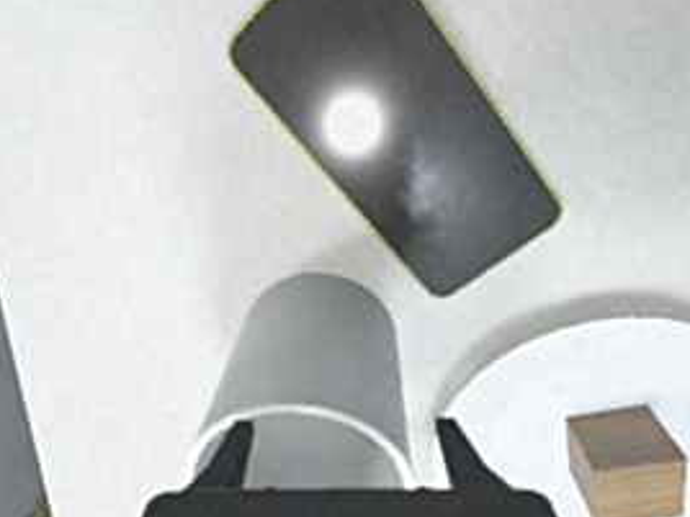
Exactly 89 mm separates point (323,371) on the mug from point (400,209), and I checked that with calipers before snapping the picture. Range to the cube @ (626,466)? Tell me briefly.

The depth is 237 mm.

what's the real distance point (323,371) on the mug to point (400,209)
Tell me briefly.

89 mm

